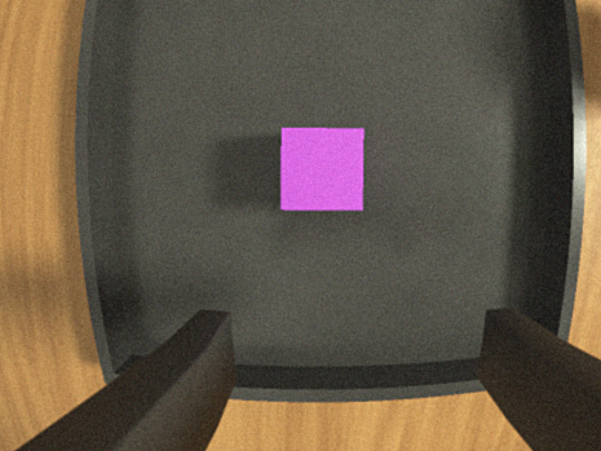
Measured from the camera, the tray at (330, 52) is 0.172 m away.
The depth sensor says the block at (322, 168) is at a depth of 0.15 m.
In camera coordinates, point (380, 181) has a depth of 0.18 m.
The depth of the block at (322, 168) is 0.15 m.
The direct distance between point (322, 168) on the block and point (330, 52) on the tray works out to 0.062 m.
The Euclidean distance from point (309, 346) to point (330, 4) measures 0.167 m.
